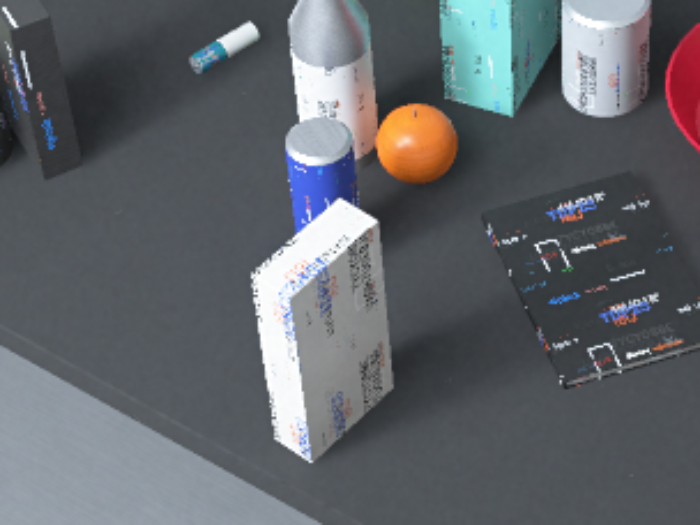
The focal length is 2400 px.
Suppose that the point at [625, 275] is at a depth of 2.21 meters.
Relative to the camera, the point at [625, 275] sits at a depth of 2.21 meters.
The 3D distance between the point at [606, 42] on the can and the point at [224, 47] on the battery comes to 0.4 meters.
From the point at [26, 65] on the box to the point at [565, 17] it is 0.51 meters.
